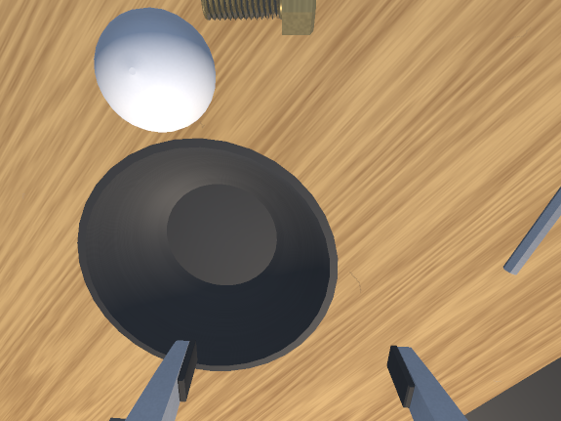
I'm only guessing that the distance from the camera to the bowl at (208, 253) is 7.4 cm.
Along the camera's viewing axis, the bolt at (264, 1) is 11 cm out.
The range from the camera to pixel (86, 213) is 11.8 cm.
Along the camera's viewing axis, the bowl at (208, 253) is 15.6 cm out.
